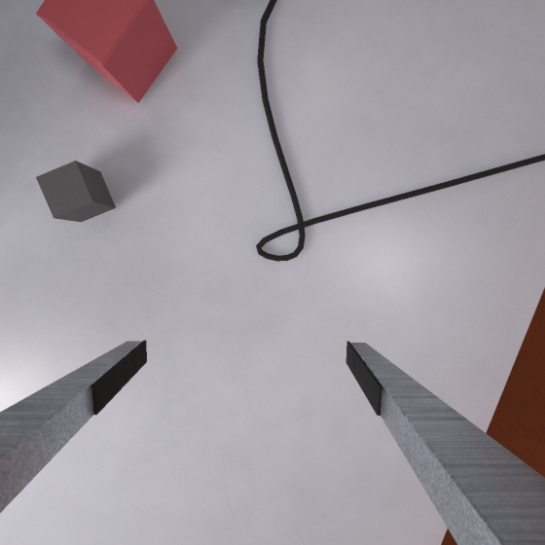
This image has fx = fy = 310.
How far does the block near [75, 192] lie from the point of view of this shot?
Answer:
0.206 meters
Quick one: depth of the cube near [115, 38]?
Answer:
0.18 meters
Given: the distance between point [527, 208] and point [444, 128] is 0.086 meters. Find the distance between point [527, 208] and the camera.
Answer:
0.229 meters
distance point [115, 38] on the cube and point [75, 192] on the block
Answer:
0.095 meters
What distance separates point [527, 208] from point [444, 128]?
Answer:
0.086 meters
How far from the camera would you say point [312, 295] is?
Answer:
0.237 meters
